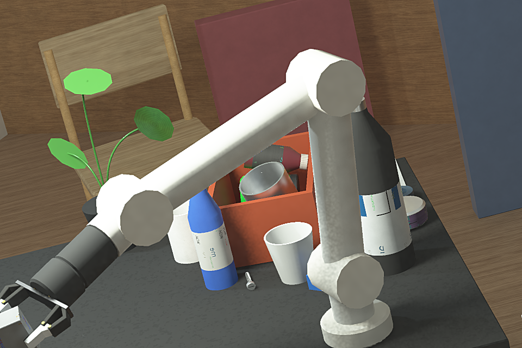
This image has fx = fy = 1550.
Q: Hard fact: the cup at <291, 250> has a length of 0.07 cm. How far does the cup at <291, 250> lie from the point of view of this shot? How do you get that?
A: 0.07 cm can't be right, so I'll go by the picture.
Real size: about 11.1 cm
Endpoints: (284, 224), (306, 280)
Size in the image = sqrt((306 - 284)^2 + (280 - 224)^2) = 60 px
Distance = focal length * real size / size in the image = 1550 * 11.1 / 60 = 286.8 cm
